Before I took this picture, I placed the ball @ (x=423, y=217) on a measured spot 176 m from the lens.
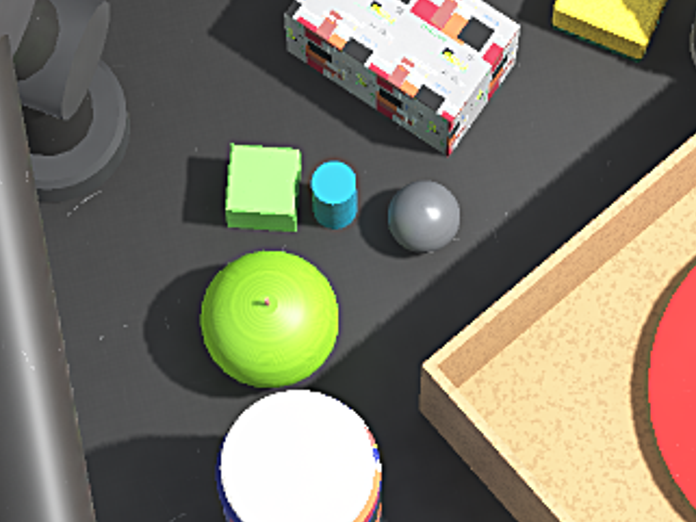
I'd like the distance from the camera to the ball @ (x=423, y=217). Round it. About 176 cm, going by the photo. Is 176 m a typo?
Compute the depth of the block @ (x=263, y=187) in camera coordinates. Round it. 177 cm.
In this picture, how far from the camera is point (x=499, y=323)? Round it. 169 cm.
